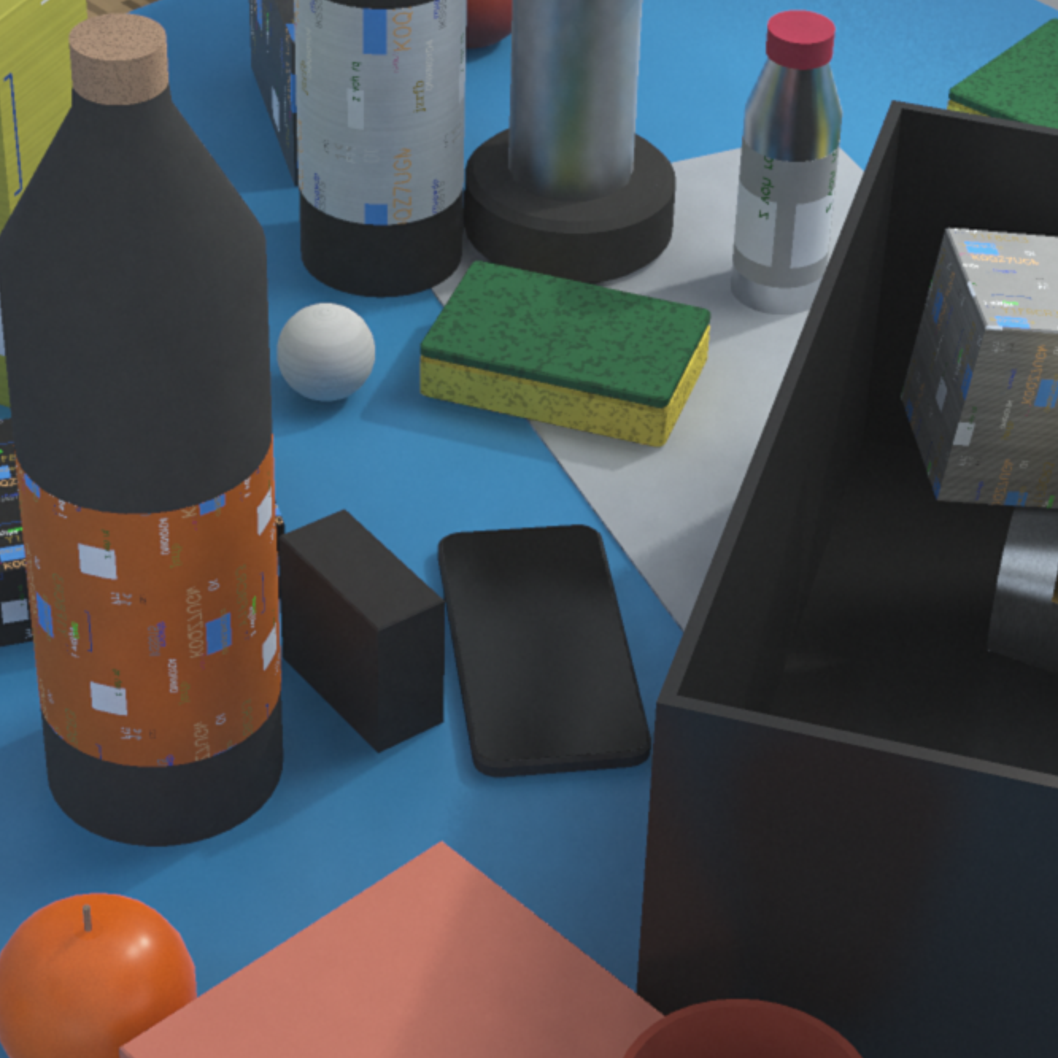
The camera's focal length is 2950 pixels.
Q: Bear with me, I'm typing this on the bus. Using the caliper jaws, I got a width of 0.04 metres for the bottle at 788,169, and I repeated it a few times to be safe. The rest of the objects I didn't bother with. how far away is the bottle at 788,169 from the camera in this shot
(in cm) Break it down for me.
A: Actual size ≈ 4.0 cm (given)
Edges: (740, 157), (836, 166)
Apparent size = √((836 - 740)² + (166 - 157)²) = 96 px
Distance from the camera = focal length × actual size / apparent size = 2950 × 4.0 / 96 = 122.9 cm
